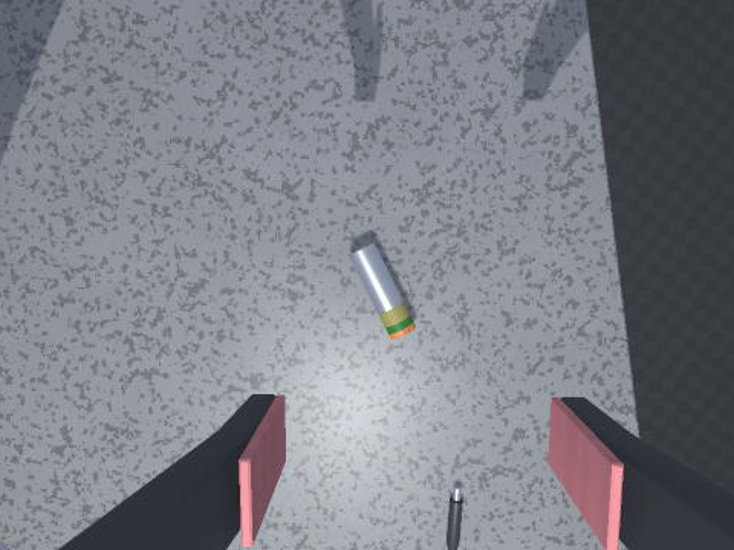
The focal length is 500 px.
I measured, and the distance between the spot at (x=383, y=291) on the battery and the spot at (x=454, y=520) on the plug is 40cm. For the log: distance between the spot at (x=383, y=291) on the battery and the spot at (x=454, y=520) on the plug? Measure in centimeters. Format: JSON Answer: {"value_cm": 40}
